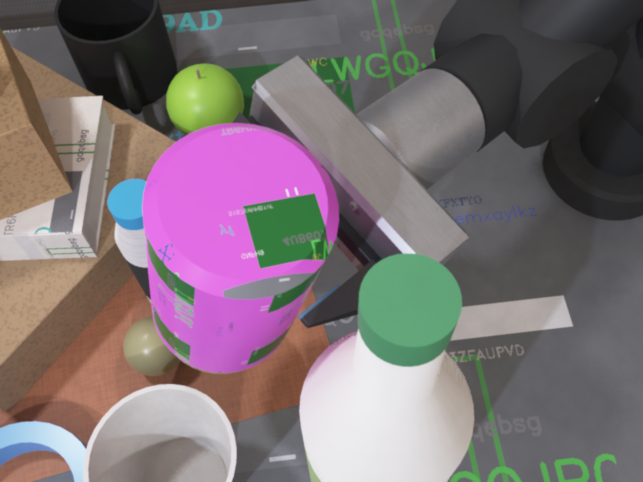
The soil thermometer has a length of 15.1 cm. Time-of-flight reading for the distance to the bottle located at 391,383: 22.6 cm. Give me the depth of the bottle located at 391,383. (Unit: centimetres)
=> The z-distance from the camera to the bottle located at 391,383 is 22.6 cm.
